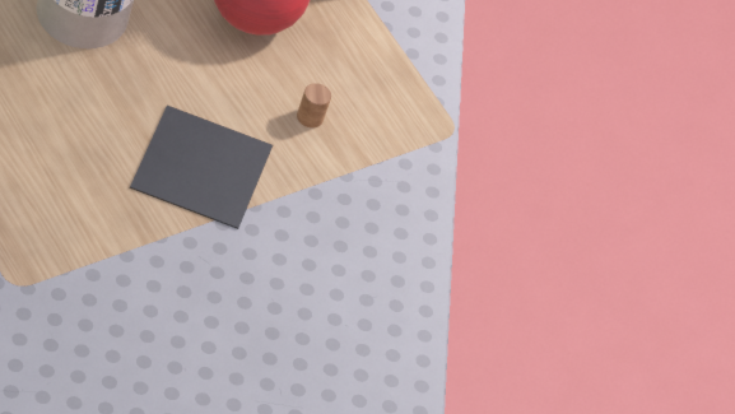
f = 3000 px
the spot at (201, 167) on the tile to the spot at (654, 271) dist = 1.17 metres.
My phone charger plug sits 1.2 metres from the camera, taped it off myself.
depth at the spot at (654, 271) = 3.44 metres.
